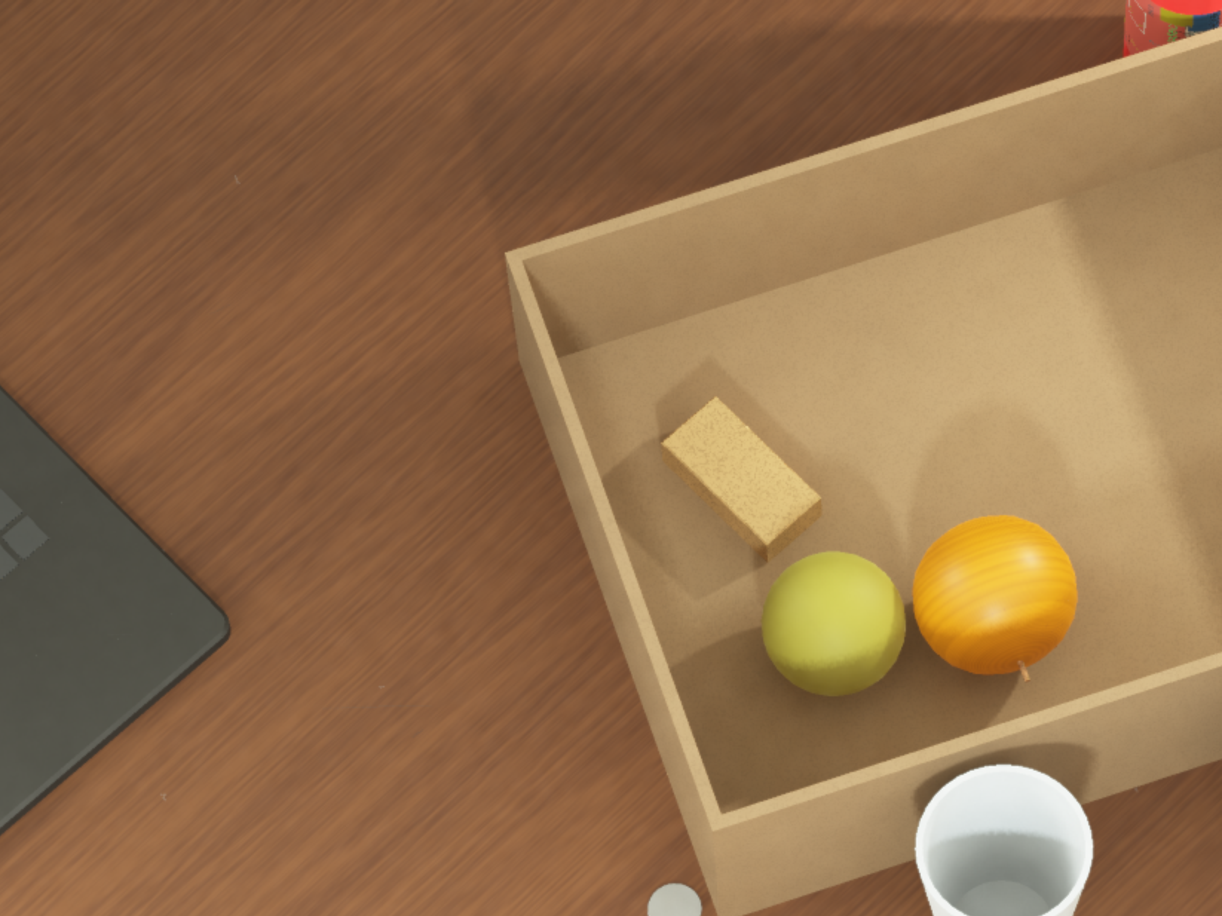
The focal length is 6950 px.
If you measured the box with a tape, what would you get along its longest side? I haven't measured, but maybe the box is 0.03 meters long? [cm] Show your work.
Depth ≈ 325.0 cm
Endpoints: (684, 423), (799, 535)
Size in the image = √((799 − 684)² + (535 − 423)²) = 161 px
Physical size = depth × size in the image ÷ focal length = 325.0 × 161 ÷ 6950 = 7.5 cm
